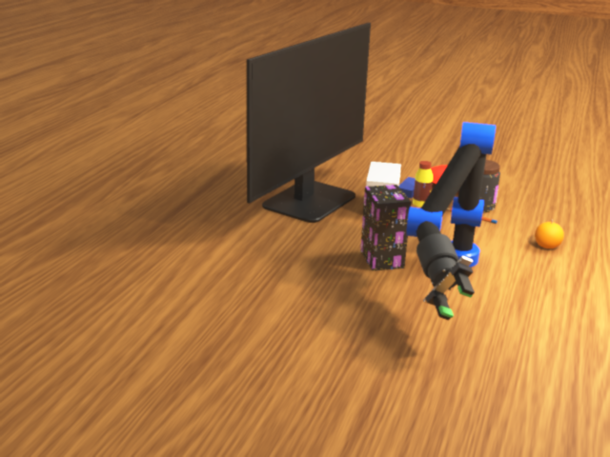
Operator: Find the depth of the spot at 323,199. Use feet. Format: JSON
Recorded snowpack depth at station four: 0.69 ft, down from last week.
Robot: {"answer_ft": 6.4}
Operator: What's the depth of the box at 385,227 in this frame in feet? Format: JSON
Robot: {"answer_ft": 5.2}
